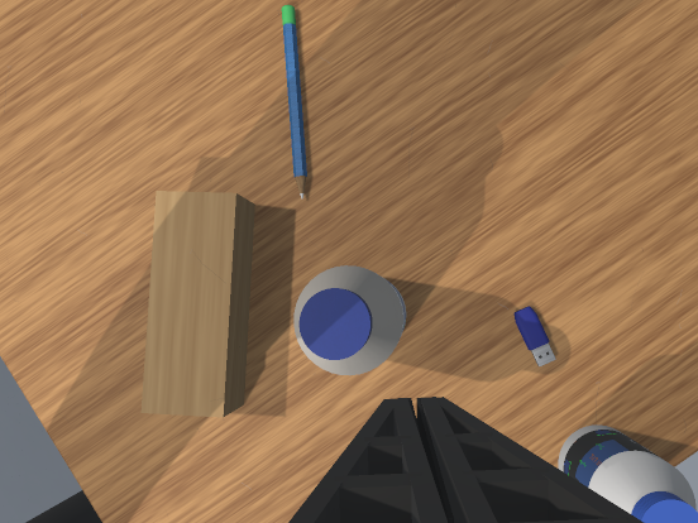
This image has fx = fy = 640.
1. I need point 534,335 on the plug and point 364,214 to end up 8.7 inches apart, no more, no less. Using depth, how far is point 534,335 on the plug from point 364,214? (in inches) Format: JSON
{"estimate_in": 5.5}
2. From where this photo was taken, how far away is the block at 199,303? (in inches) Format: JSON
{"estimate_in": 15.7}
